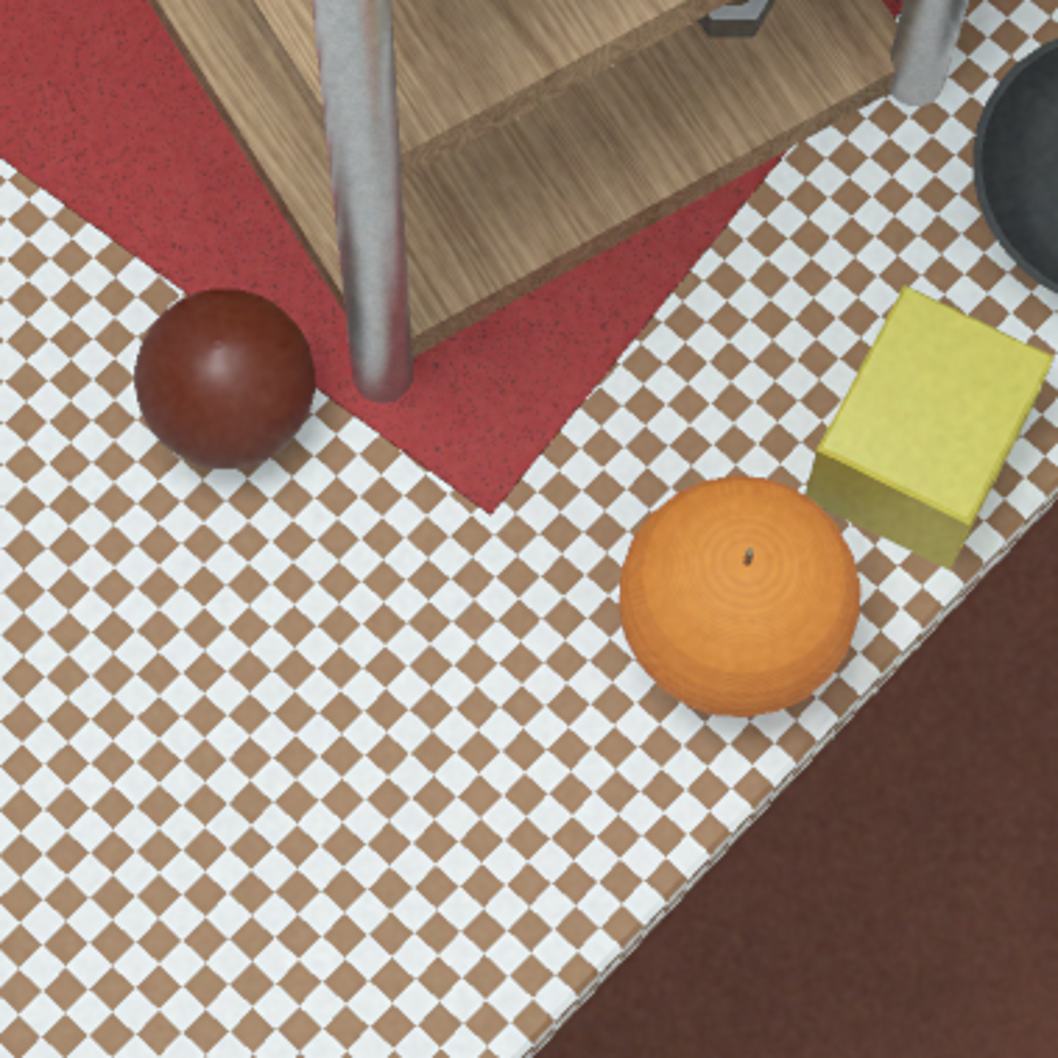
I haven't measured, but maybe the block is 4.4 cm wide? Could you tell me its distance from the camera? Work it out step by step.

Physical size ~ 5.2 cm
Edges: (850, 388), (1003, 464)
Size in the image = sqrt((1003 - 850)**2 + (464 - 388)**2) = 171 px
Focal length ~ 3340 px
Distance = focal length * physical size / size in the image = 3340 * 5.2 / 171 = 101.6 cm
